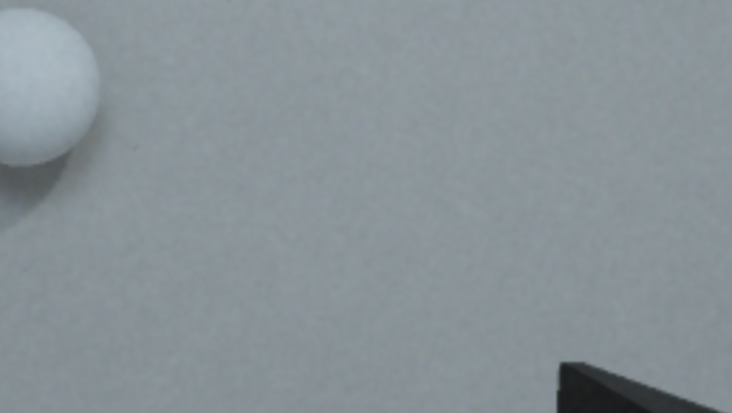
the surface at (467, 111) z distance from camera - 10.6 in
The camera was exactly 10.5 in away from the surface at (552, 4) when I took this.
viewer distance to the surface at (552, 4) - 10.5 in
